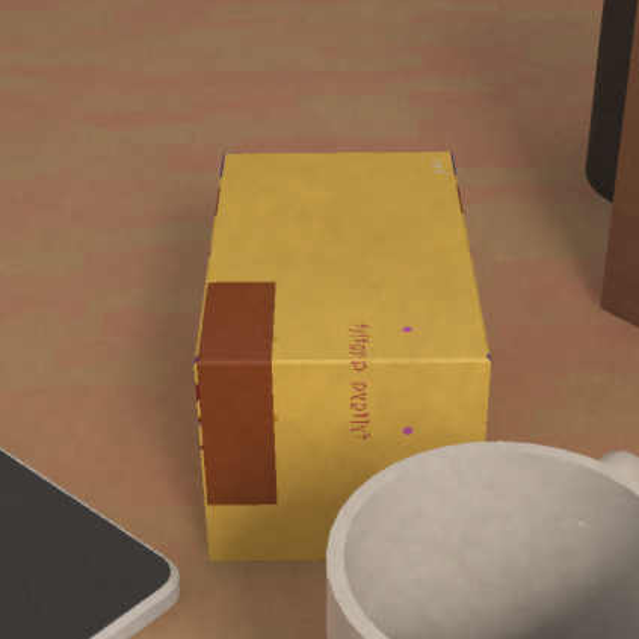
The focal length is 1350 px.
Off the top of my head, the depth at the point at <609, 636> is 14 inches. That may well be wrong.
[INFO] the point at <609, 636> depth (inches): 11
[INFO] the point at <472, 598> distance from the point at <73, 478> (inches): 6
